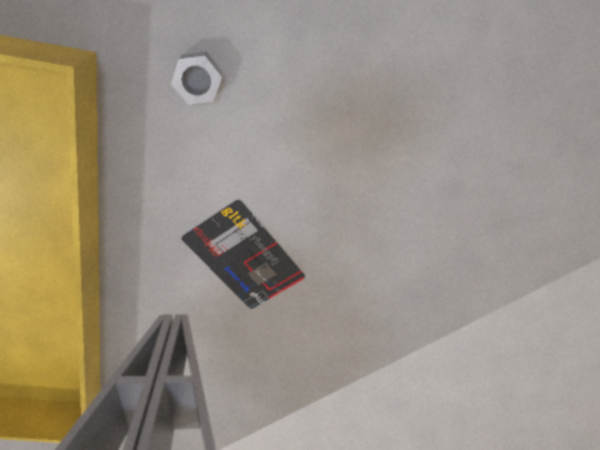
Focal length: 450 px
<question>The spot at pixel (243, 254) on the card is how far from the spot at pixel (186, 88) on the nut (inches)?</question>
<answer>About 5 in</answer>
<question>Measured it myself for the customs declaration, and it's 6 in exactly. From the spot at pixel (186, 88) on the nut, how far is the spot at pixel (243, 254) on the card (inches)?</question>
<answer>6 in</answer>
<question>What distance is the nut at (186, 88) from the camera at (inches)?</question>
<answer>About 12.3 in</answer>
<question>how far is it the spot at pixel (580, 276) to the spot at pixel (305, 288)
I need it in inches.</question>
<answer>About 58.4 in</answer>
